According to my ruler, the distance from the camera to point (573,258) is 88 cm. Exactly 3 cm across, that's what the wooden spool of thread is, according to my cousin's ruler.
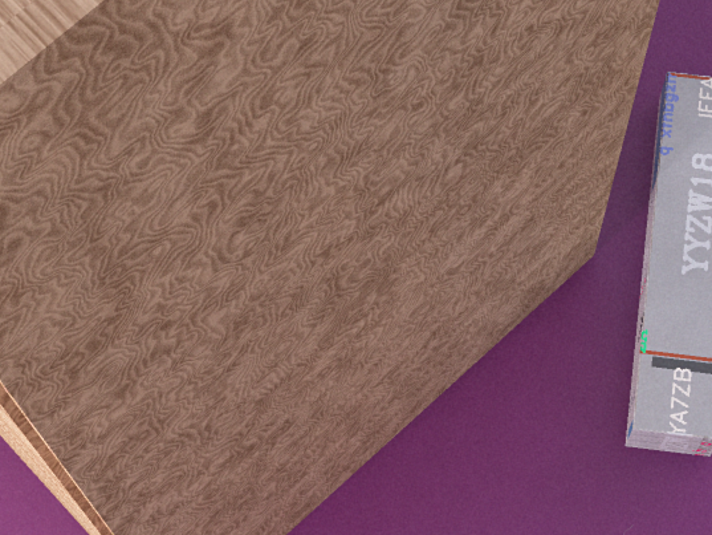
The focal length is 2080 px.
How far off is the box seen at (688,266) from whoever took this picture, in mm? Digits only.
873
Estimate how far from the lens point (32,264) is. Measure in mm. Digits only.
448
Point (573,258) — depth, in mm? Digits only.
880
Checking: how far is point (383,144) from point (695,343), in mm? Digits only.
333
